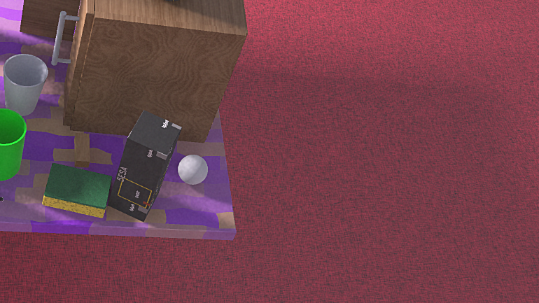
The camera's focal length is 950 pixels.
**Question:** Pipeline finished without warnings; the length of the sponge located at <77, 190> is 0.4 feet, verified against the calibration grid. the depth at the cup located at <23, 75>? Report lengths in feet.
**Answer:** 6.6 feet

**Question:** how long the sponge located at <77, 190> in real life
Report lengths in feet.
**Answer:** 0.4 feet

